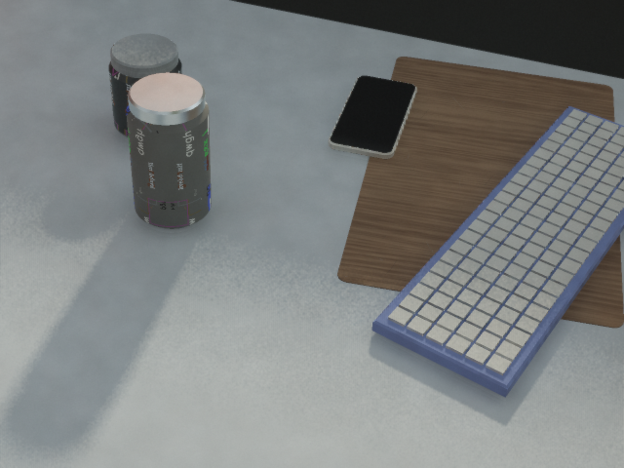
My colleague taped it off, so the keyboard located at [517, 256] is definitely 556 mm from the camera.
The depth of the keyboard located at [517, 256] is 556 mm.
